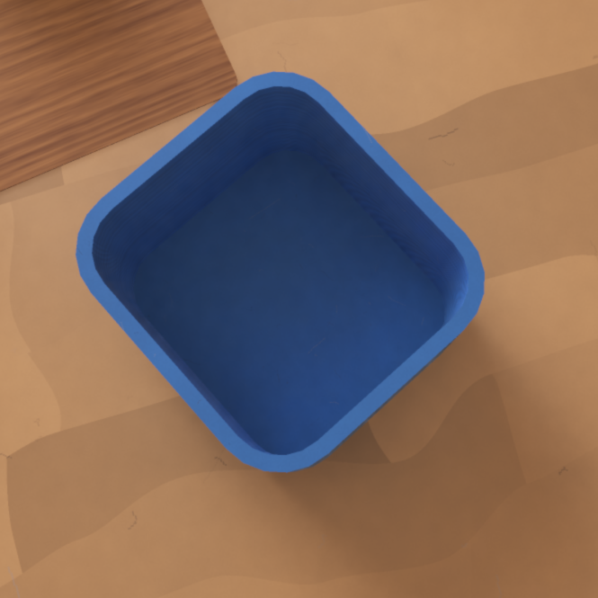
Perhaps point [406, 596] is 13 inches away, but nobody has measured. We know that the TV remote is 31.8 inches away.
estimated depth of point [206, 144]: 13.8 inches
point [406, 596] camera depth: 14.6 inches
